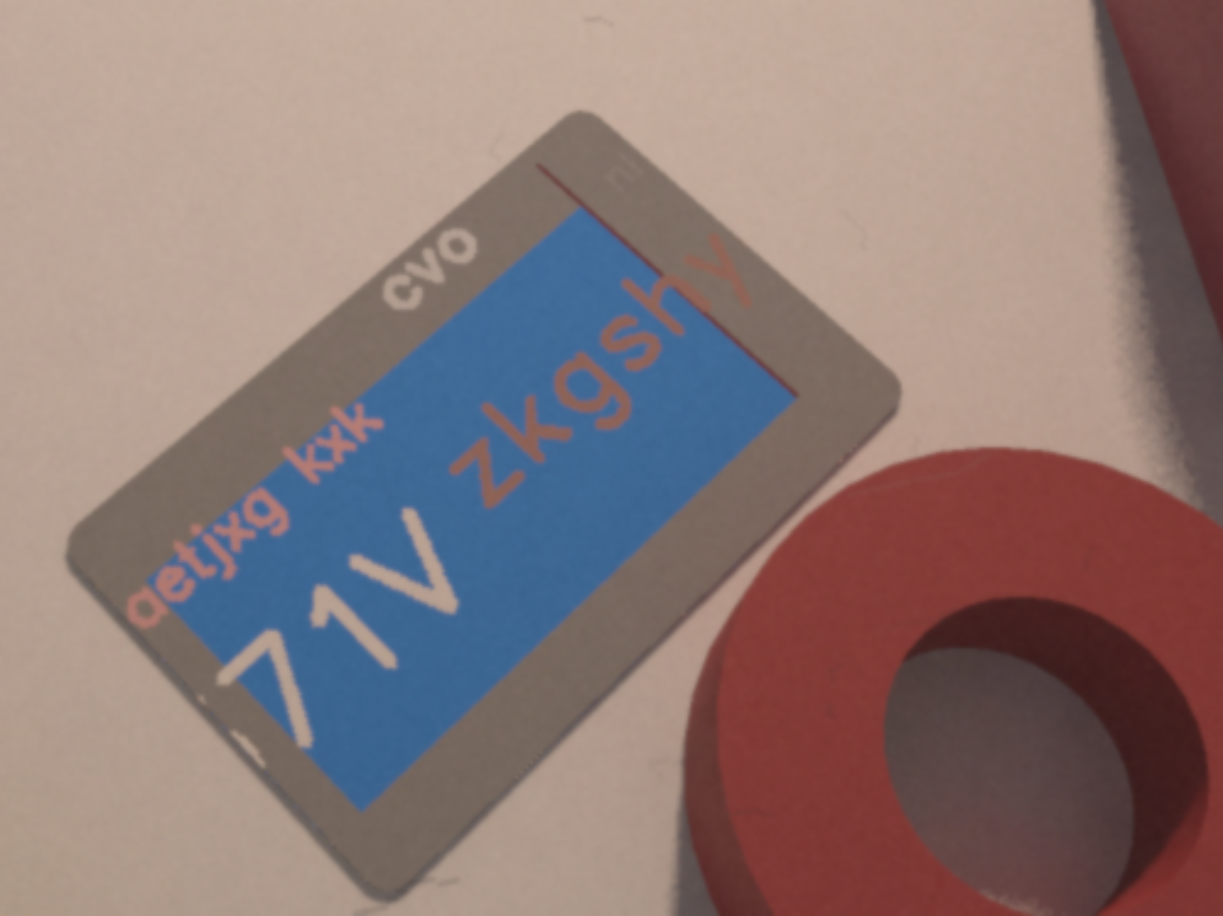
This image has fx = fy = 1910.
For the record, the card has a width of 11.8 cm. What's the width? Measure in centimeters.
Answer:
11.8 cm
